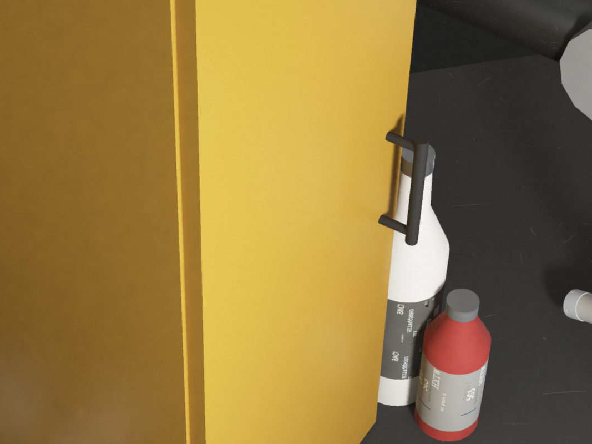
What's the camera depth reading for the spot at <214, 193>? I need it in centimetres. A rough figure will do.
About 101 centimeters
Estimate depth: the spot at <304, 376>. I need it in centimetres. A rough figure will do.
About 131 centimeters
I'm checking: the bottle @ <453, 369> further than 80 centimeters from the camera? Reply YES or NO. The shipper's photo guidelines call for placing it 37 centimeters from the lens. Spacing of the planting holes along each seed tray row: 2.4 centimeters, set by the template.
YES
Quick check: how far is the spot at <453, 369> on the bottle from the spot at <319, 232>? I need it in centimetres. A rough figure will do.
About 31 centimeters
